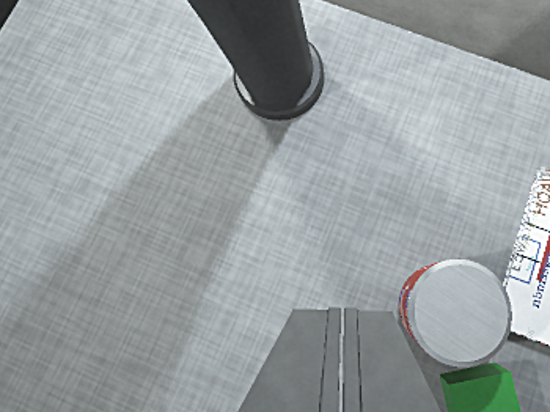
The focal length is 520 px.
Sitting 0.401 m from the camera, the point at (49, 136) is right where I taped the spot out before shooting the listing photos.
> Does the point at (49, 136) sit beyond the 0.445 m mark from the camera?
no
